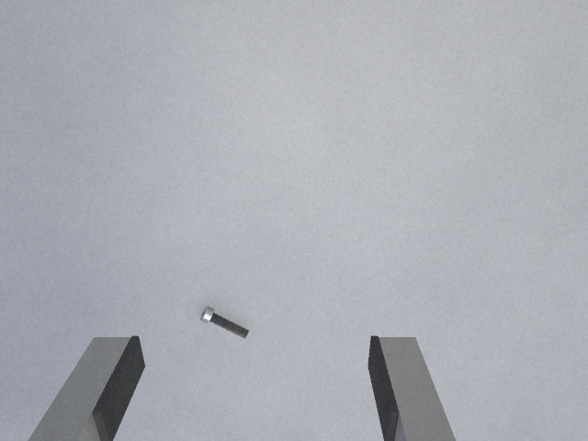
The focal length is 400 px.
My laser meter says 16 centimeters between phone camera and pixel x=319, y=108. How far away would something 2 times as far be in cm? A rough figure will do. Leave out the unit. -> 32
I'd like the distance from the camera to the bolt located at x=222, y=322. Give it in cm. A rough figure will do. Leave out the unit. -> 20
